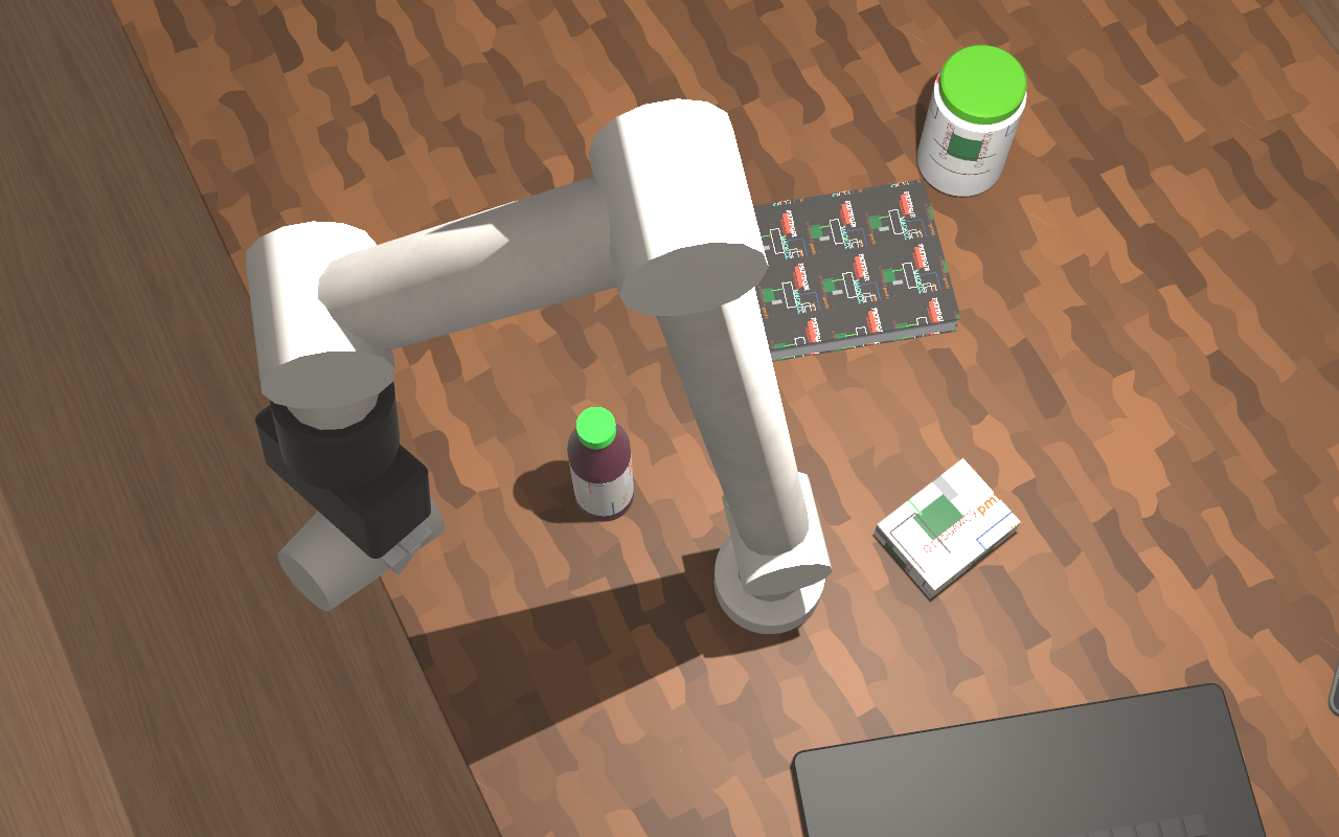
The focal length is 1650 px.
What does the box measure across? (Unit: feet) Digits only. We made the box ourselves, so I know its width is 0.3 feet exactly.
0.3
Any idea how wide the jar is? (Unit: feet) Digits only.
0.2
